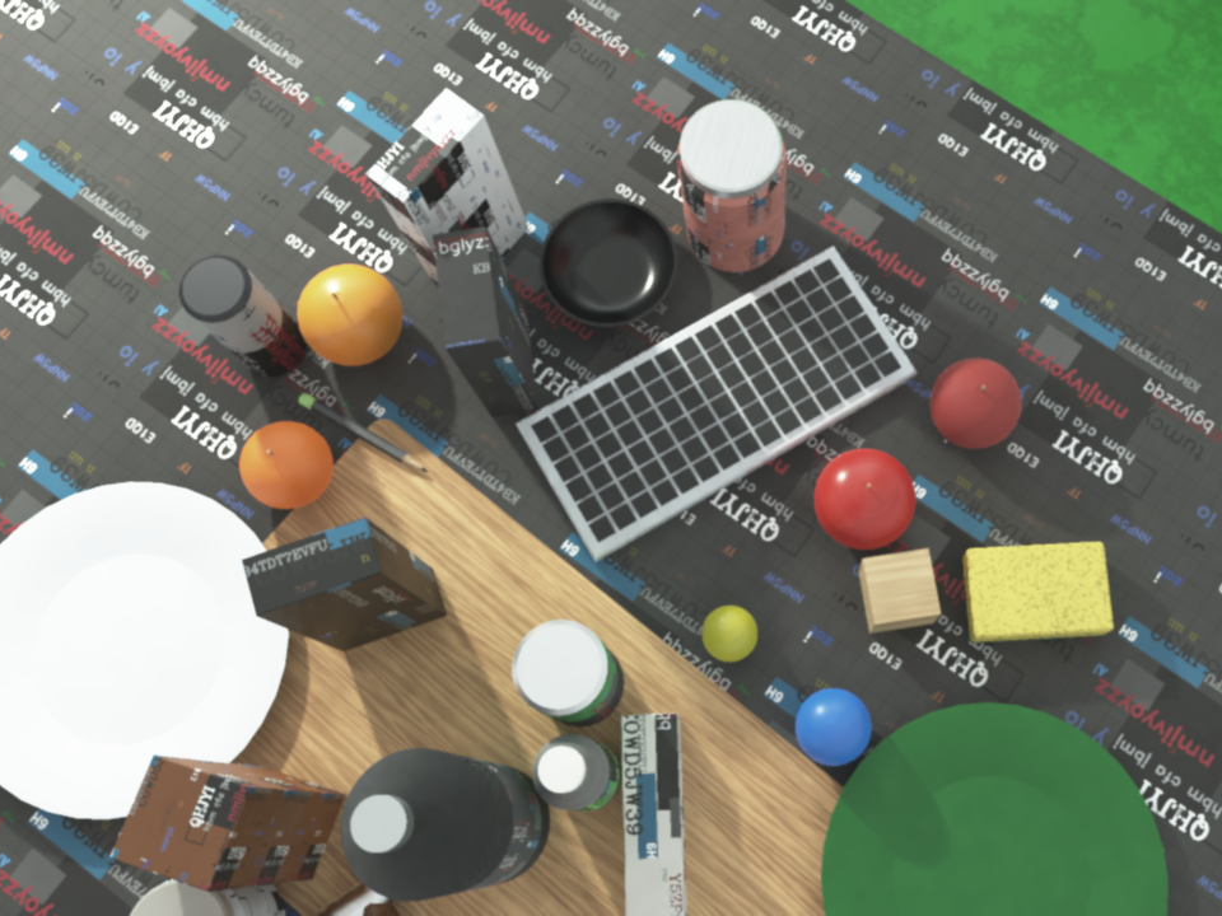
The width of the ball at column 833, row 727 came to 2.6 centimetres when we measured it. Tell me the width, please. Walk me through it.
Actual size ≈ 2.6 cm (your figure)
Answer: 2.6 cm
